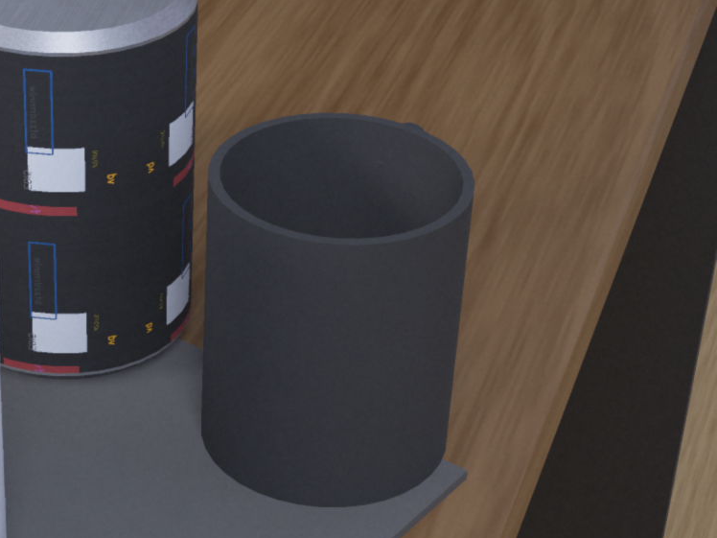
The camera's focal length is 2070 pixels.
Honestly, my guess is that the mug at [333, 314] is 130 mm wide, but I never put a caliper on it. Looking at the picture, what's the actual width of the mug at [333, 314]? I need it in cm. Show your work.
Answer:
Depth: about 54.4 cm
Opposite edges: (204, 296), (458, 324)
Apparent size = sqrt((458 - 204)^2 + (324 - 296)^2) = 256 px
Physical size = depth * apparent size / focal length = 54.4 * 256 / 2070 = 6.7 cm
